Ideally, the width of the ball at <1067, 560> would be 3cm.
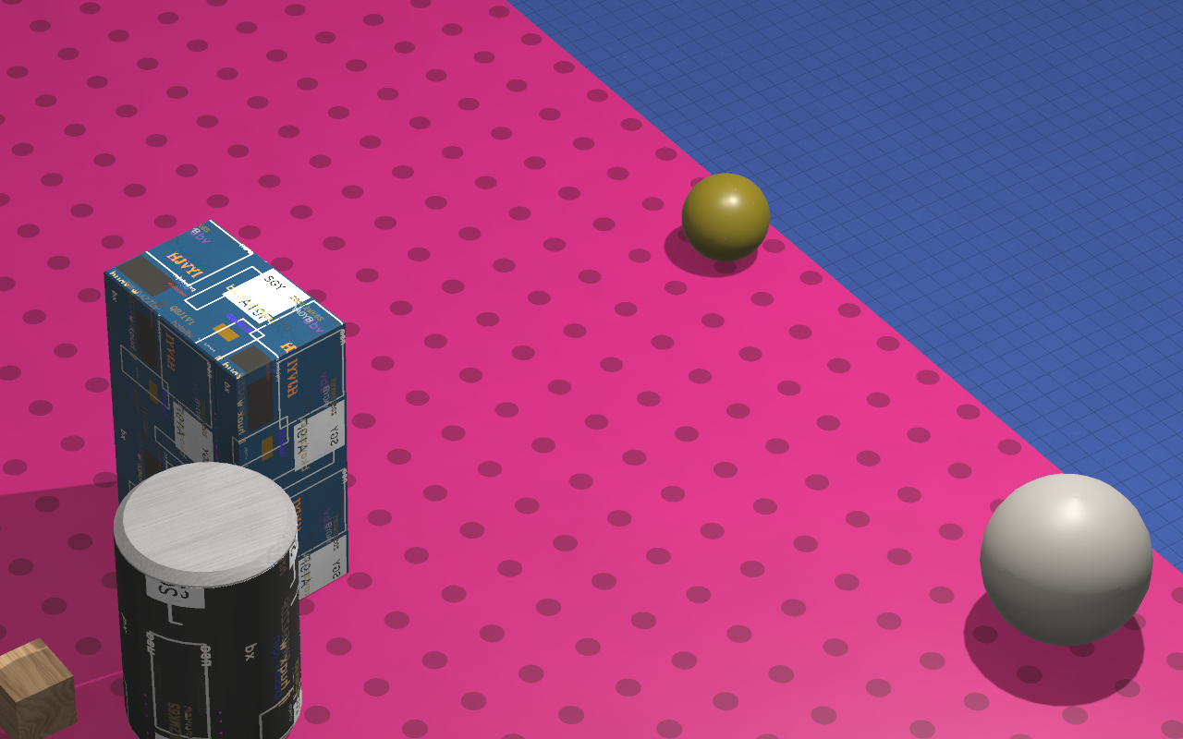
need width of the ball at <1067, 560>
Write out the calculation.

Distance from the camera ≈ 163.0 cm
Endpoints: (1005, 499), (1127, 621)
Span in the image = sqrt((1127 - 1005)^2 + (621 - 499)^2) = 173 px
Focal length ≈ 3830 px
True span = distance from the camera * span in the image / focal length = 163.0 * 173 / 3830 = 7.4 cm
